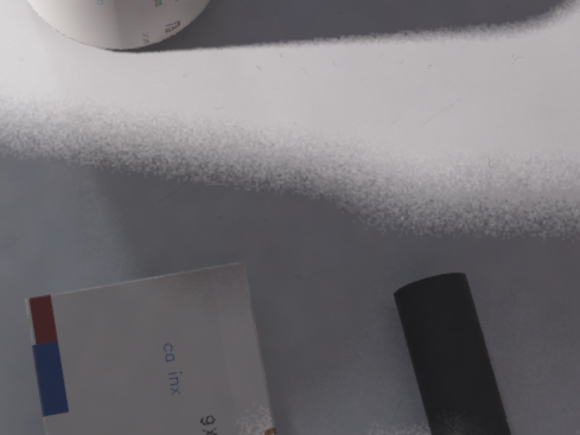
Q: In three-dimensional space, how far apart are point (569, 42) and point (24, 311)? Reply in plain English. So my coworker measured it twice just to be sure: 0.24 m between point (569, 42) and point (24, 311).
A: It comes to 0.24 m.
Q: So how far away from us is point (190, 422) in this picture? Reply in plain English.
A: That's 0.594 m.
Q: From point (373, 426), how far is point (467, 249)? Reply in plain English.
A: I get 0.078 m.
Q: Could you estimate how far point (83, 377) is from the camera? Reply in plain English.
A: Depth: 0.597 m.
